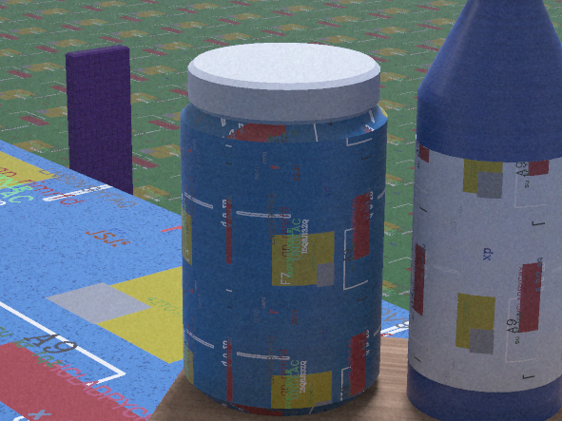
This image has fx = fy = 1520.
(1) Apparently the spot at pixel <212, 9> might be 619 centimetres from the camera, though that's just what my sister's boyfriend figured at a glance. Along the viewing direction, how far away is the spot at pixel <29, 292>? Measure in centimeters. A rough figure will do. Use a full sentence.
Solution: The depth of the spot at pixel <29, 292> is 87 centimetres.
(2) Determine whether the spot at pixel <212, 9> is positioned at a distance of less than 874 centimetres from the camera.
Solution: yes
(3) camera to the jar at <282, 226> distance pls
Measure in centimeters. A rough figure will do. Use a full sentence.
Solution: The camera sees the jar at <282, 226> at a depth of 54 centimetres.
